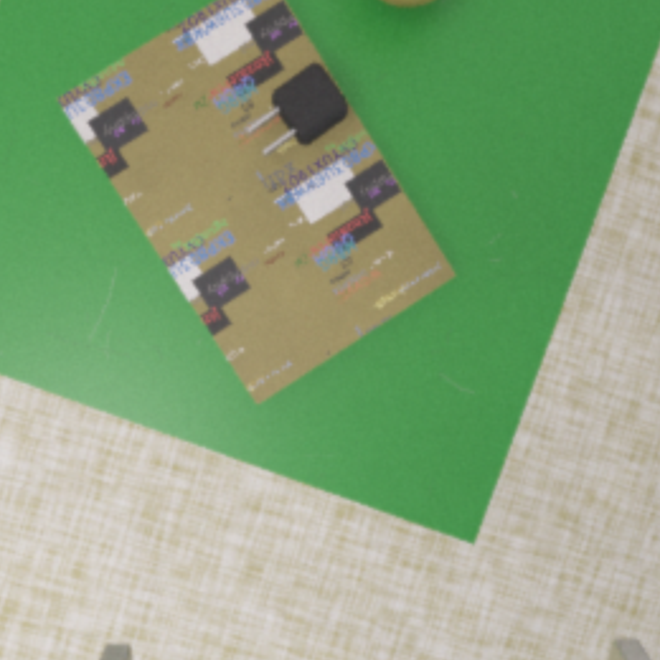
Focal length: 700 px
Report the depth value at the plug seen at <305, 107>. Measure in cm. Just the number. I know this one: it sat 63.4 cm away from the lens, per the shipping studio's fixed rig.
63.4
